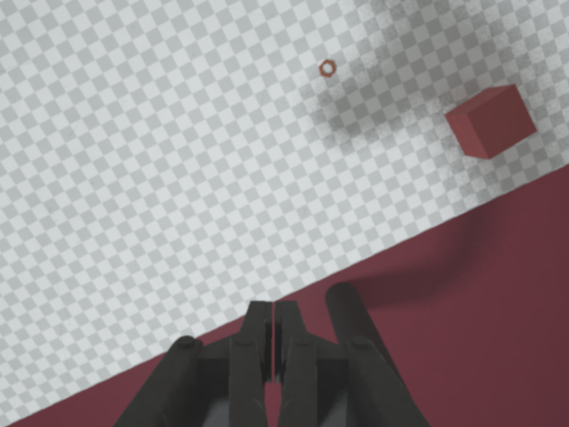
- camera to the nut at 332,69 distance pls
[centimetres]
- Close to 33.6 cm.
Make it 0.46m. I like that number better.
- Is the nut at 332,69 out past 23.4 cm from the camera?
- Yes.
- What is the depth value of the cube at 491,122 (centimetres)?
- It's roughly 31.5 cm from the lens.
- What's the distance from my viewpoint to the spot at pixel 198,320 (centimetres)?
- 38.7 cm.
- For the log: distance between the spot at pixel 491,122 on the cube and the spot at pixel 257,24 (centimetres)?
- 19.9 cm or so.
